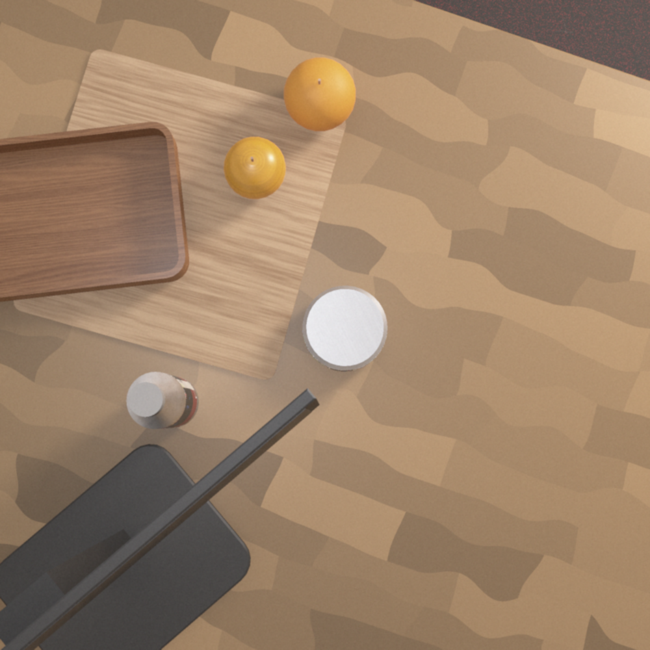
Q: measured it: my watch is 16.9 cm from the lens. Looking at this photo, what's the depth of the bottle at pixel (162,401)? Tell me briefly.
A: It's about 83.9 cm away.
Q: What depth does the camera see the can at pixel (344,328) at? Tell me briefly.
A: Depth: 96.5 cm.
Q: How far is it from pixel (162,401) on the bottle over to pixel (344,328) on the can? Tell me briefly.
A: It comes to 21.4 cm.
